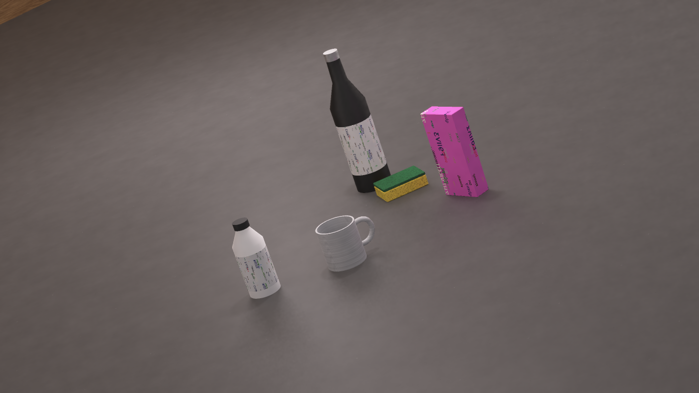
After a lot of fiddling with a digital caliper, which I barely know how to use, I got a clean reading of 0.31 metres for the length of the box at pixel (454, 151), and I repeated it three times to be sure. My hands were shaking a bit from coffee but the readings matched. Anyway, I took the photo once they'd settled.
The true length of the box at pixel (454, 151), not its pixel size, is 0.31 metres.
